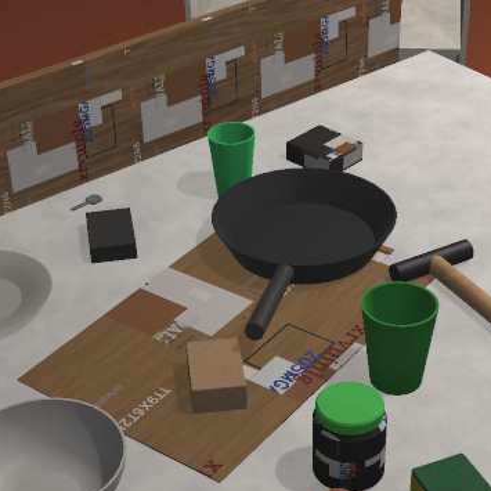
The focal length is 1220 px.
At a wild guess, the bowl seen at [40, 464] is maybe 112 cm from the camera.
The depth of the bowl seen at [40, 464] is 130 cm.
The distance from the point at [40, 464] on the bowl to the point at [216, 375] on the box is 22 cm.
